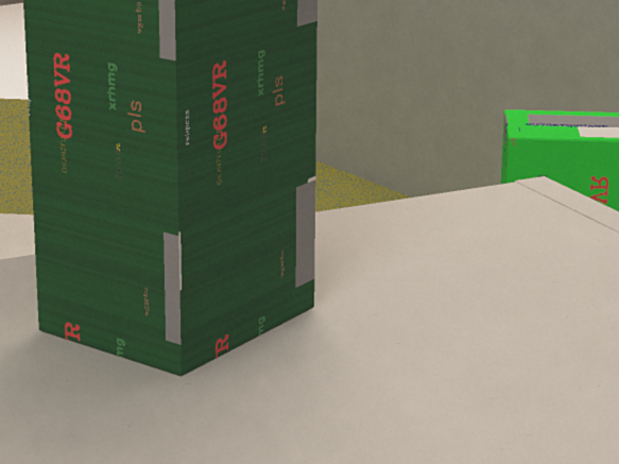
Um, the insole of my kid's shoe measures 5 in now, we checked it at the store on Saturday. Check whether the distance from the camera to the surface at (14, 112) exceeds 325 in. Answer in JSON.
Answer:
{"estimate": false}
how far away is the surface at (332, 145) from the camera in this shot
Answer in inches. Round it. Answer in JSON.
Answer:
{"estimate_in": 196}
